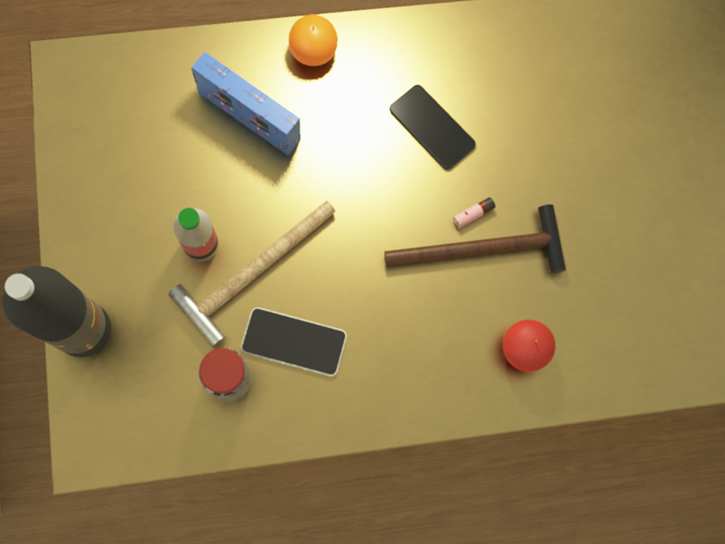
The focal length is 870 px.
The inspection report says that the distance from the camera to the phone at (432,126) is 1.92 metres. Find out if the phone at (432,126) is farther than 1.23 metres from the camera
yes
